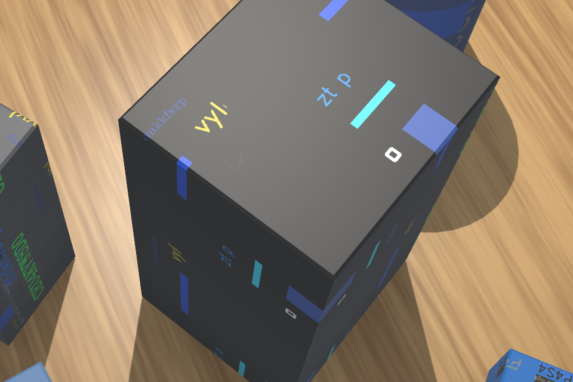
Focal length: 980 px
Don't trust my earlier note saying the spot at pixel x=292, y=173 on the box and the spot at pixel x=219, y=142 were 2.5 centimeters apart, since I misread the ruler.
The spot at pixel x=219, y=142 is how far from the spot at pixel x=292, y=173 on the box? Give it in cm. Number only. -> 1.9
